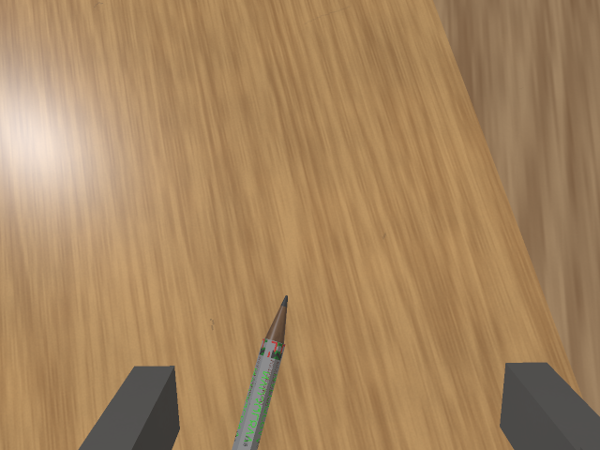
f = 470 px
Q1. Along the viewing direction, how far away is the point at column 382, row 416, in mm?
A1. 189

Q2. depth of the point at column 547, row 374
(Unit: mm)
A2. 141

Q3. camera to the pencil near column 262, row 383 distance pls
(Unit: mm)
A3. 184

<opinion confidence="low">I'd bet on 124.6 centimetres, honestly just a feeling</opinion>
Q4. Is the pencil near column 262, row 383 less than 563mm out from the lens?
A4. yes

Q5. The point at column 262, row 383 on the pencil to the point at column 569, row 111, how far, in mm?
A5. 191

